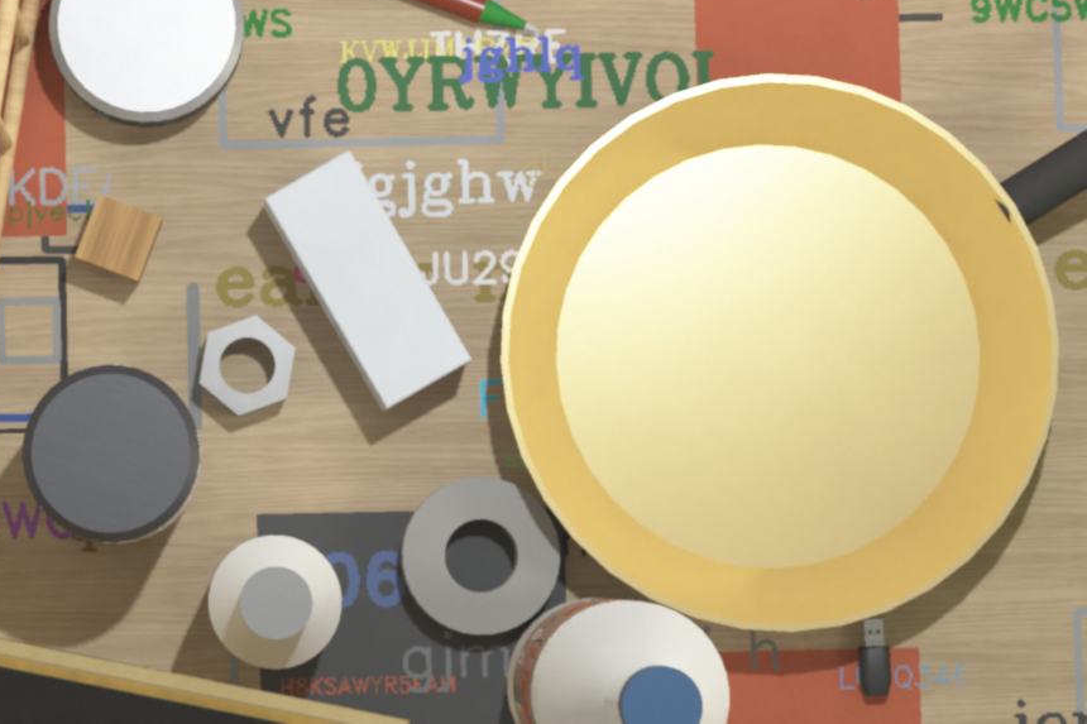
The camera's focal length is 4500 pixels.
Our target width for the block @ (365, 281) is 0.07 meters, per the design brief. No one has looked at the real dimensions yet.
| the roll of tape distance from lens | 1.96 meters |
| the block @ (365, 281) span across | 0.04 meters |
